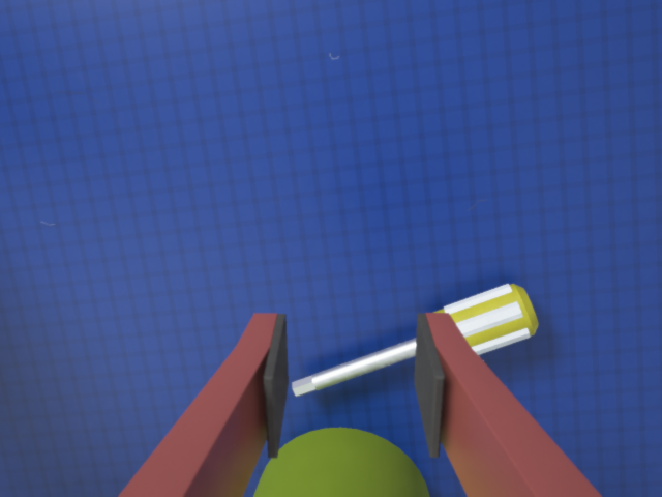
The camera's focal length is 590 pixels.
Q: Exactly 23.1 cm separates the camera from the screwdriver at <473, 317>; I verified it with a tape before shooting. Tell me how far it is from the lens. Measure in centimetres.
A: 23.1 cm.
